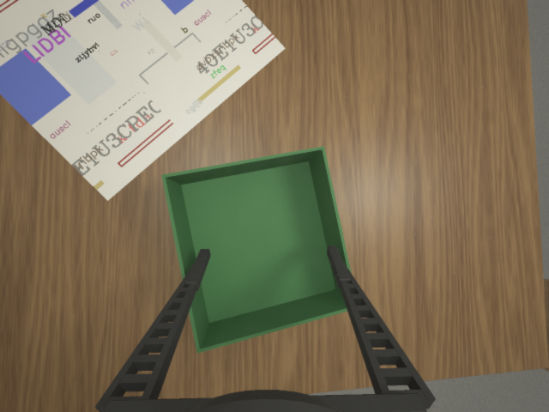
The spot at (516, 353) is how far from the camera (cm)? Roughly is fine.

approximately 23 cm

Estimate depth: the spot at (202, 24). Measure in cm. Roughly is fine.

approximately 20 cm

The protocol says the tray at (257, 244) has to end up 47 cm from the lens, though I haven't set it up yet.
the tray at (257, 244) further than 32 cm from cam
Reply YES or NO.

NO

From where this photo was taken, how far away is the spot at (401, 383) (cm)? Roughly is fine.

approximately 10 cm

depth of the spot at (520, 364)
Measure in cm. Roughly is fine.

approximately 23 cm

